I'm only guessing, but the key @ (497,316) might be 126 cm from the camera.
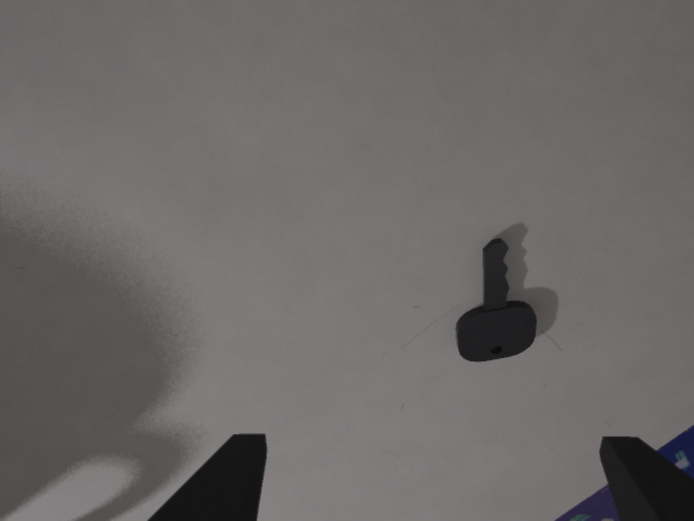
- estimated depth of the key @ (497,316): 19 cm.
